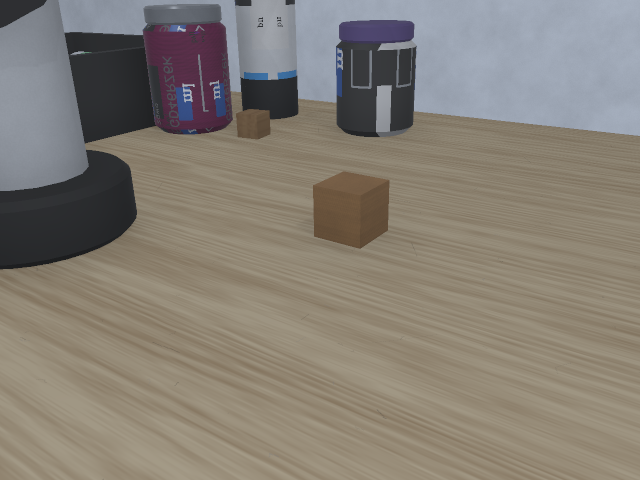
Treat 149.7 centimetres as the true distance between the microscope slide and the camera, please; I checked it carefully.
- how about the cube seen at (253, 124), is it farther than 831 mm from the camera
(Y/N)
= N
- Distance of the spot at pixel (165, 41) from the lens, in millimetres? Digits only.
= 513
